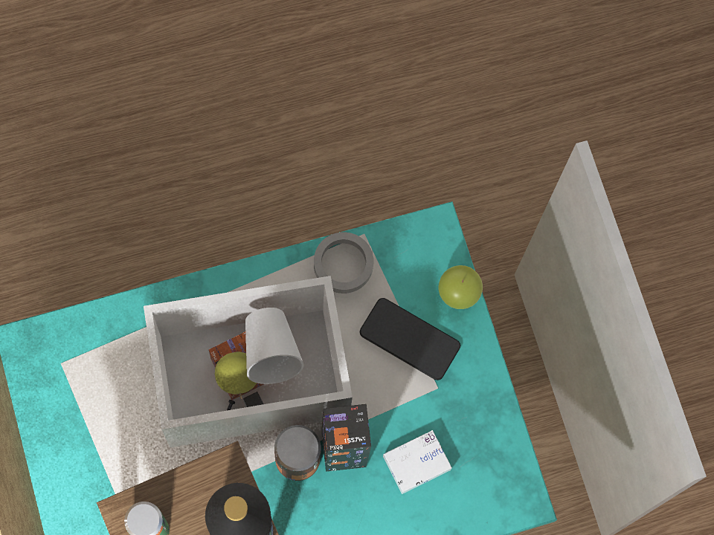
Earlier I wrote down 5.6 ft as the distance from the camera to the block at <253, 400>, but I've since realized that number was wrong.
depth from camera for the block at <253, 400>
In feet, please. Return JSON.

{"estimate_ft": 8.8}

